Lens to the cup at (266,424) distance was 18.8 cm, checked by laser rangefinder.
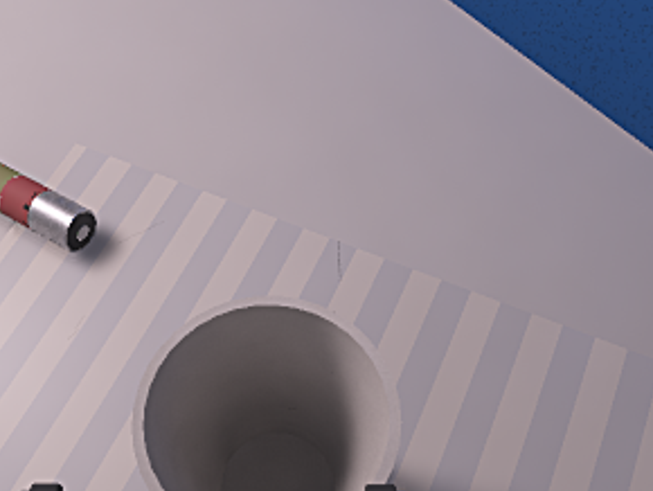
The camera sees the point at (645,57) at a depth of 49.2 cm.
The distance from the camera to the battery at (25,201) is 22.2 cm.
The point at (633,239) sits 24 cm from the camera.
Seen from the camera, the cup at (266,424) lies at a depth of 18.8 cm.
